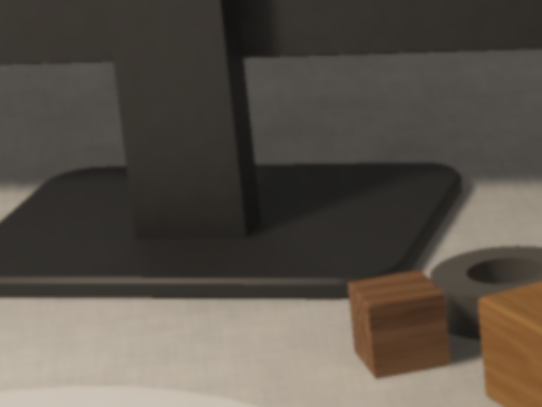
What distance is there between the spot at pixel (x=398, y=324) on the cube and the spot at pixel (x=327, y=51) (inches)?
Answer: 7.4in
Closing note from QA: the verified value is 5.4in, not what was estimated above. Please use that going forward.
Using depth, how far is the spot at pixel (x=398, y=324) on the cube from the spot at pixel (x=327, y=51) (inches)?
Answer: 5.4in
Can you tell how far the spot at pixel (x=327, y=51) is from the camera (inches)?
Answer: 31.3in
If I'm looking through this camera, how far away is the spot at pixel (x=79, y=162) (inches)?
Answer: 36.9in
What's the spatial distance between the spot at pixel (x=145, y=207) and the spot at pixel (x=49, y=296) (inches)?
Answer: 1.9in
